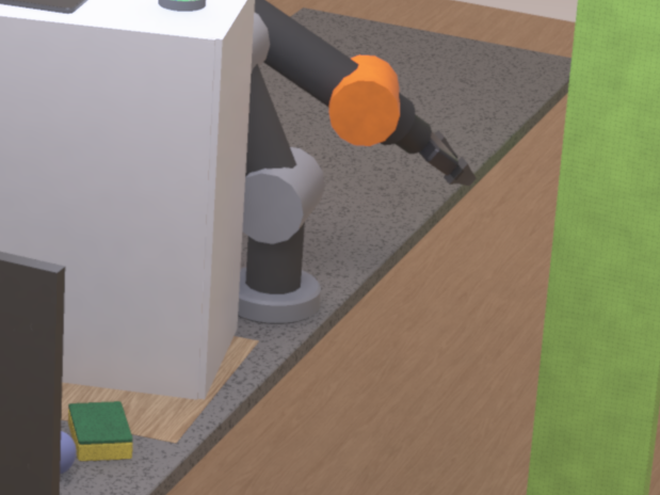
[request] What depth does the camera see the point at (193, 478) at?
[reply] 17.2 ft.
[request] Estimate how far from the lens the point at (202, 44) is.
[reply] 11 ft.
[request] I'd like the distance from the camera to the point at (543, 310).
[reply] 19.9 ft.
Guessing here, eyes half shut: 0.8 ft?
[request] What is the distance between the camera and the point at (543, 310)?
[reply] 19.9 ft.
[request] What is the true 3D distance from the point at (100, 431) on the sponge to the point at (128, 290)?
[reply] 0.7 ft.
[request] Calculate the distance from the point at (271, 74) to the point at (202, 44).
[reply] 4.6 ft.
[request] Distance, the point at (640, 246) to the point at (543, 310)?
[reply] 4.7 ft.
